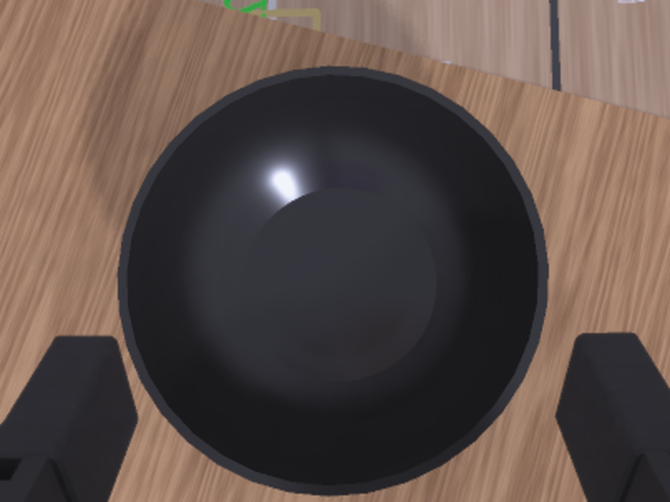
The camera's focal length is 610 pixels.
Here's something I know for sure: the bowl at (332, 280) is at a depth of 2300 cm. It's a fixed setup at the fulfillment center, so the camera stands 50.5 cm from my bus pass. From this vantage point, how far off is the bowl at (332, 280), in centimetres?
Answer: It looks closer to 21.7 cm, so I'd double-check that 2300 cm.
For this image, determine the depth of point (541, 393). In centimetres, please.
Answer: Approx. 20.8 cm.
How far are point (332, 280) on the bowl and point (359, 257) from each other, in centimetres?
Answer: Approx. 1.3 cm.
